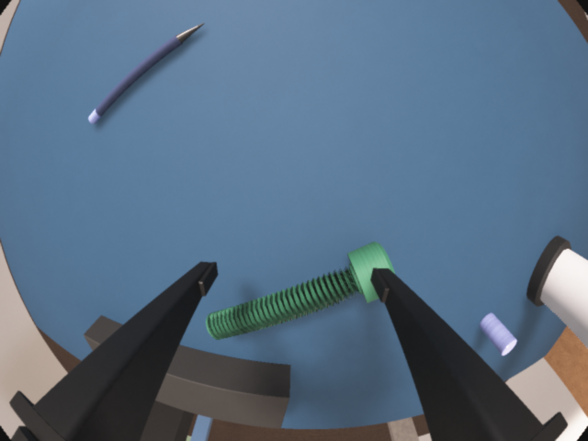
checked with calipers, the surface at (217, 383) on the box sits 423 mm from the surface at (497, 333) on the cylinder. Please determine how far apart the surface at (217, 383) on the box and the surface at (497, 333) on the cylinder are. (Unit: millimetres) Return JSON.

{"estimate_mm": 423}

